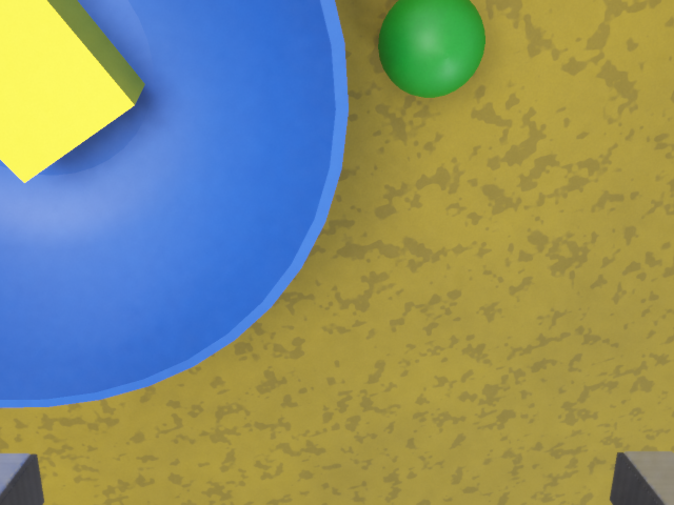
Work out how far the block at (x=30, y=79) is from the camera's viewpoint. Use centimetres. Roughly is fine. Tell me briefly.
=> Depth: 16cm.
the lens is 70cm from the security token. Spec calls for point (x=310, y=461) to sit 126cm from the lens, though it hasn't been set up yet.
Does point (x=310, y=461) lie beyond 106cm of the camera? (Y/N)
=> N
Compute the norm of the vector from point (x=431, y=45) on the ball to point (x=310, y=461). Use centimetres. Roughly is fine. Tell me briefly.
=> roughly 20cm
